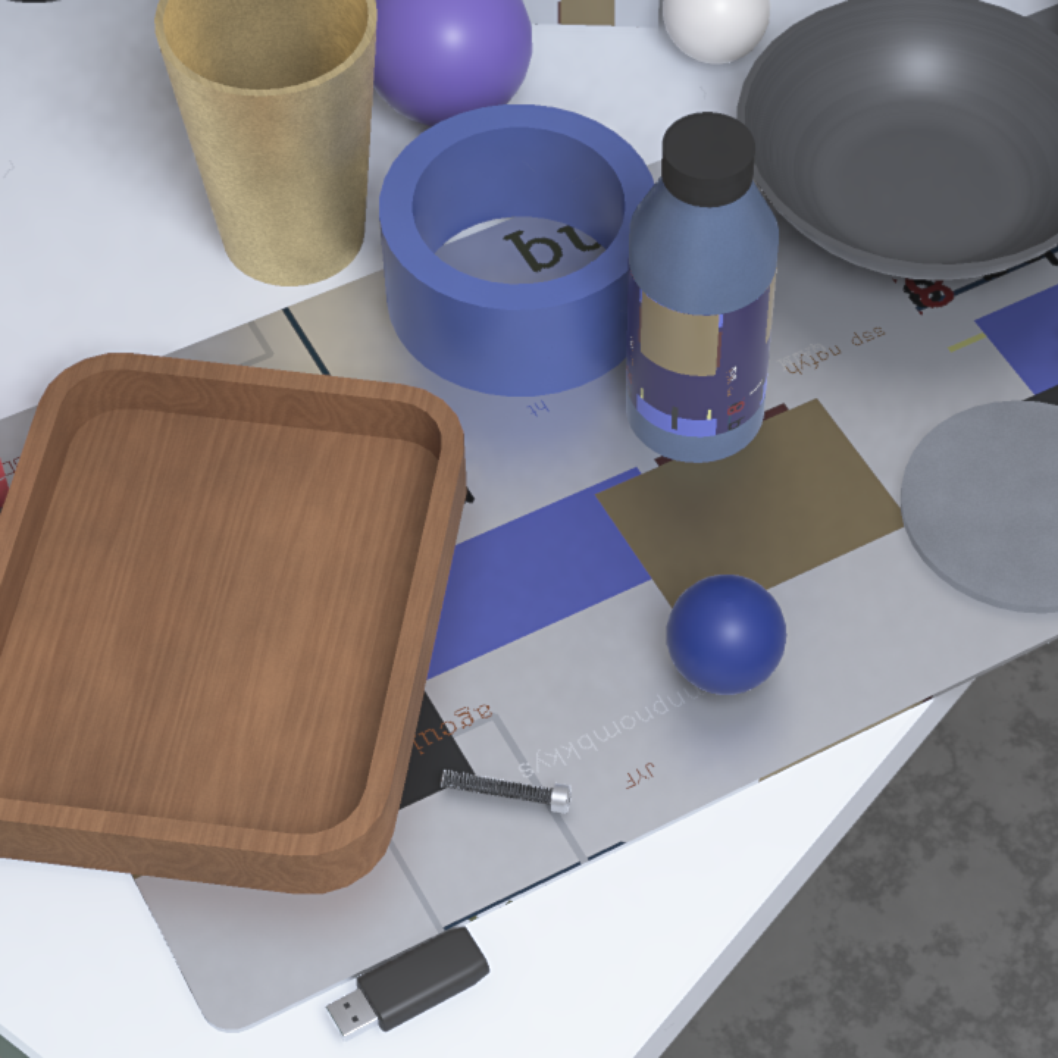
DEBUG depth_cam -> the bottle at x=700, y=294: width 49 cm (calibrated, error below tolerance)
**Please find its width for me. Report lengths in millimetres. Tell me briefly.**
49 cm can't be right. It looks like about 49 mm.

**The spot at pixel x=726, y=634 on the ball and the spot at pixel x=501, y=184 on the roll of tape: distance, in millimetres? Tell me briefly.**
Around 228 mm, point to point.

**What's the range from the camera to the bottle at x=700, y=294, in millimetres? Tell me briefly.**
About 890 mm from the camera.

